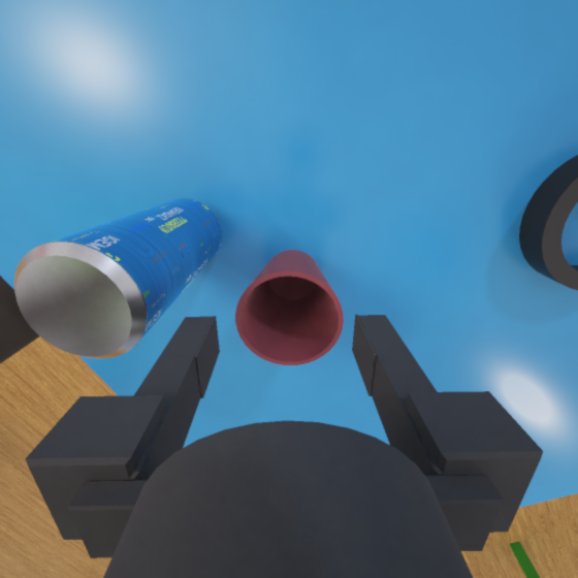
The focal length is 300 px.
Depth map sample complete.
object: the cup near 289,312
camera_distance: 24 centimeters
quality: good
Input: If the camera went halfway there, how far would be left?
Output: That would be 12 centimeters.
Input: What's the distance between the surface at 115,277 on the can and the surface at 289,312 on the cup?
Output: Straight line: 14.6 centimeters.
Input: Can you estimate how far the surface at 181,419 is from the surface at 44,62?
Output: I get 25.1 centimeters.
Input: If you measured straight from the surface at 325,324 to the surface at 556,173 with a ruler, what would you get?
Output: I get 19.1 centimeters.
